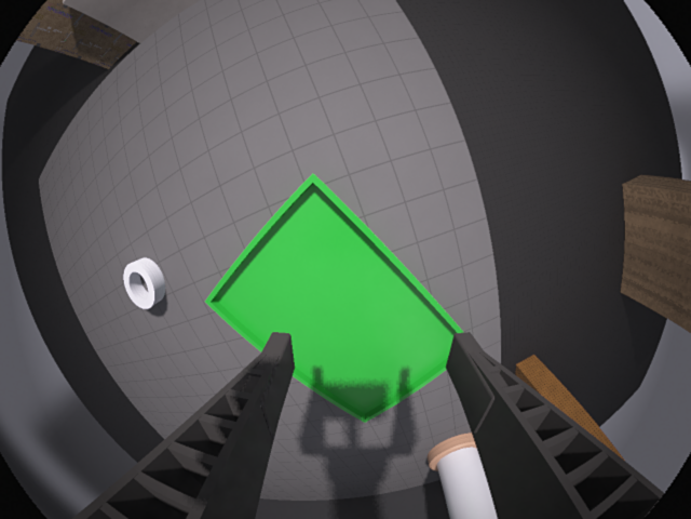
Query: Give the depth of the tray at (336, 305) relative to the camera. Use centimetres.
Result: about 20.6 cm
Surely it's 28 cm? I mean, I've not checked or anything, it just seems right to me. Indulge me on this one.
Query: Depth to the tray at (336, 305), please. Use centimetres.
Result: about 20.6 cm
